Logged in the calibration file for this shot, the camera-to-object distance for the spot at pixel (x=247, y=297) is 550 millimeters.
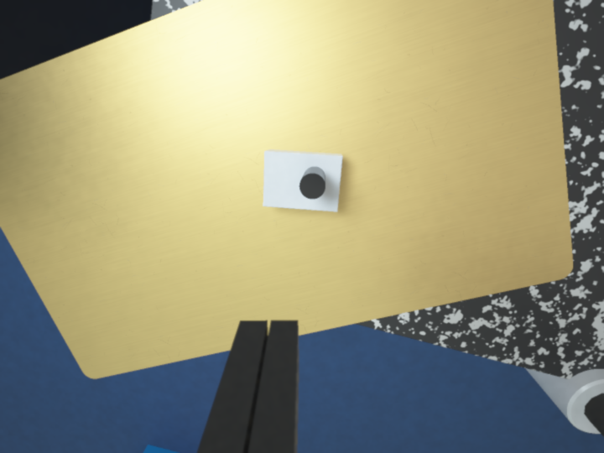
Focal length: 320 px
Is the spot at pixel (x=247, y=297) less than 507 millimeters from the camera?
nope
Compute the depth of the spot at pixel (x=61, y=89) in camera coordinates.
about 472 millimeters
